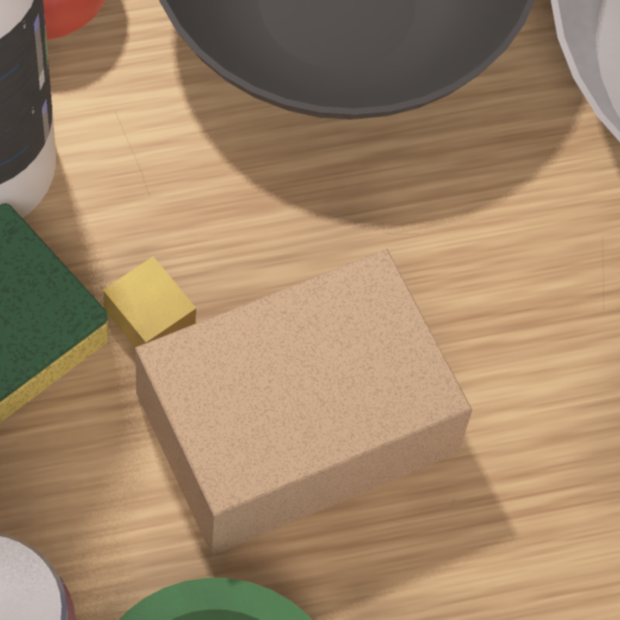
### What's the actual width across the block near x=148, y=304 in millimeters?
The physical width of the block near x=148, y=304 comes out to 31 mm.

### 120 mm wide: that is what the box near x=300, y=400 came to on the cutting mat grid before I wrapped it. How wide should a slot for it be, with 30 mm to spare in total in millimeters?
That would be 150 mm.

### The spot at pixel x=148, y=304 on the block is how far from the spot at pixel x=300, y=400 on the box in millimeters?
As the crow flies, the spot at pixel x=300, y=400 on the box to the spot at pixel x=148, y=304 on the block is 88 mm.

